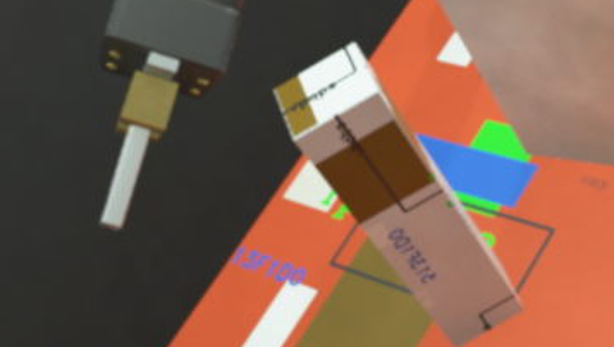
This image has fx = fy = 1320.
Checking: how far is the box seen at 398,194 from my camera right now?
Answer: 65 cm.
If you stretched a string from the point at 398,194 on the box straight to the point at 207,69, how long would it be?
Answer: 11.5 cm.
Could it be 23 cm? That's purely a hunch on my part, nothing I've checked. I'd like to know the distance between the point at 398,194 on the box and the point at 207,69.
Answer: 11.5 cm.
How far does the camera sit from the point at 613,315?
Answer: 70.7 cm.
